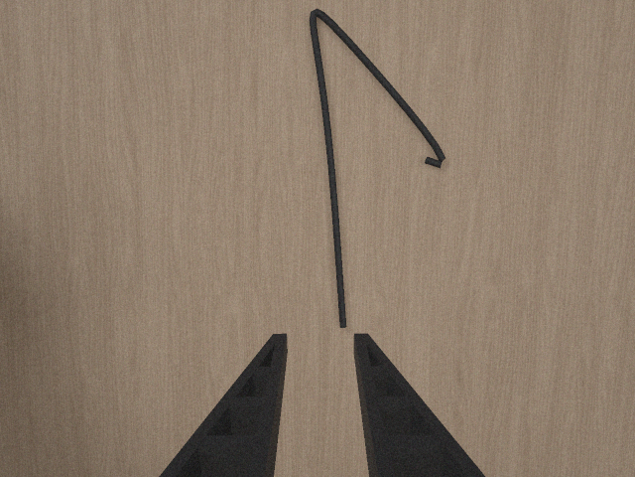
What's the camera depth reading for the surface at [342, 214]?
I'd estimate 13.7 in.
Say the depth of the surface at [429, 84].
The depth is 13.1 in.
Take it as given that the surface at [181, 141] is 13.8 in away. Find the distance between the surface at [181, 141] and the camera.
The camera is 13.8 in from the surface at [181, 141].
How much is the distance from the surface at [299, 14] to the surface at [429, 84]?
It comes to 4.9 in.
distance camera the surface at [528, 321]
That's 13.7 in.
